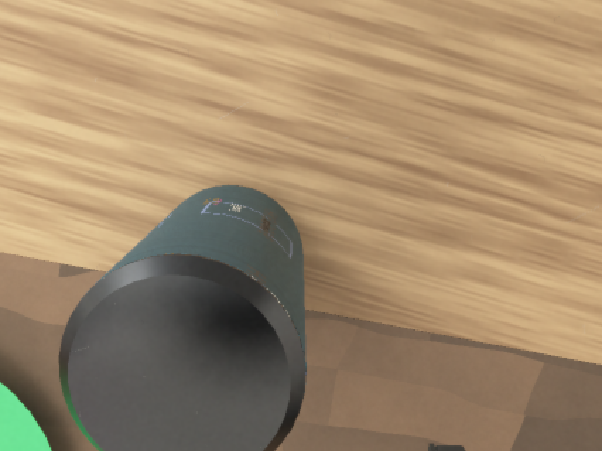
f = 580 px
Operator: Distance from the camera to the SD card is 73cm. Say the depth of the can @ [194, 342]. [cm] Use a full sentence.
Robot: Measured from the camera, the can @ [194, 342] is 14.8cm away.
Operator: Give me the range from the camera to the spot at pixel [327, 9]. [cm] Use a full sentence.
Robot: The range from the camera to the spot at pixel [327, 9] is 24.6cm.
